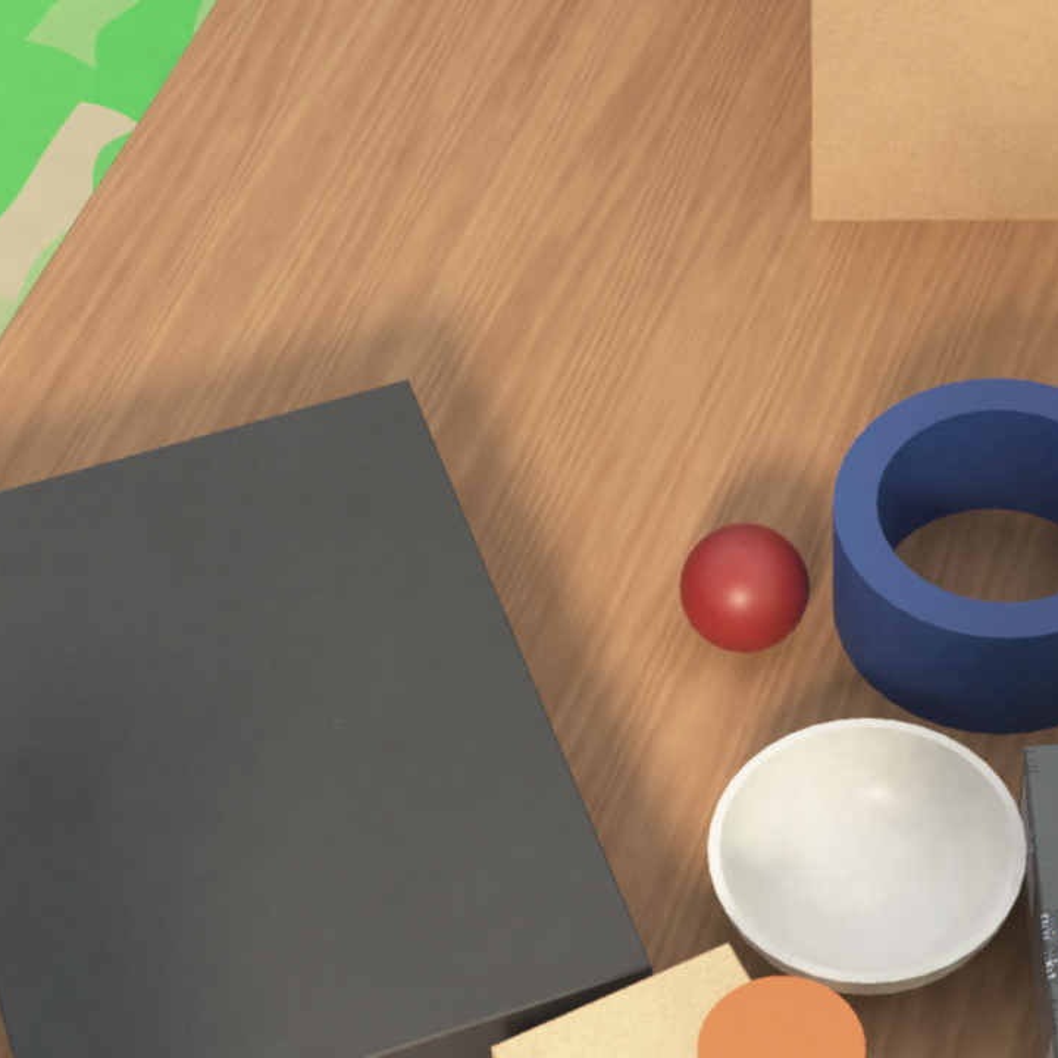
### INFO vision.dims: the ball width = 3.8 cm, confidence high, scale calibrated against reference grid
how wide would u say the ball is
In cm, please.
3.8 cm

